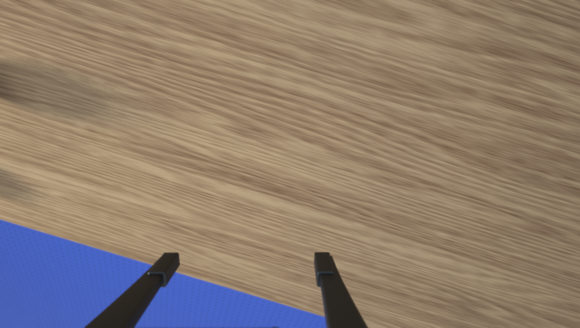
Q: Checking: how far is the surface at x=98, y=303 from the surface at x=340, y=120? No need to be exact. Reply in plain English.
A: Approximately 238 cm.
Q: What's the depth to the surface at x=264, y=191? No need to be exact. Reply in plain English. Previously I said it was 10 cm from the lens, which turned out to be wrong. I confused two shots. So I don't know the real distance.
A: 26 cm from the camera.
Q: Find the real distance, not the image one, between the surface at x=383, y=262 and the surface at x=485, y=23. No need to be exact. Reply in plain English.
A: Around 20 cm, point to point.
